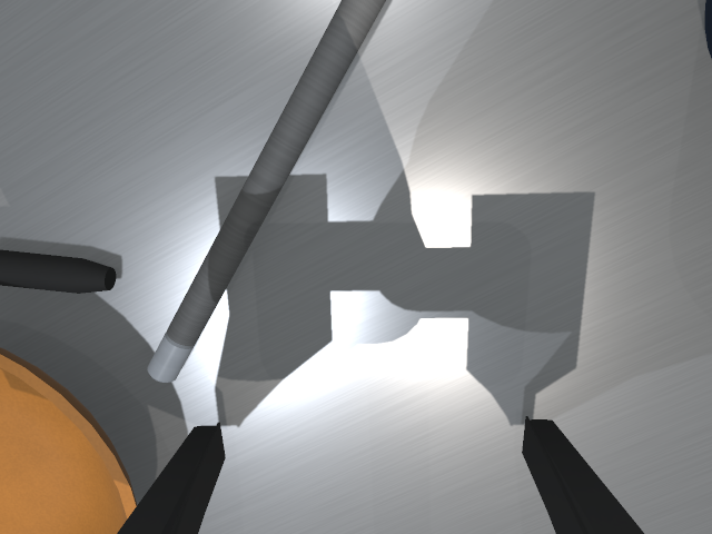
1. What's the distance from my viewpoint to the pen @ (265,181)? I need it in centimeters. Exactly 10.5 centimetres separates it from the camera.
Based on your figure, 10.5 centimetres.
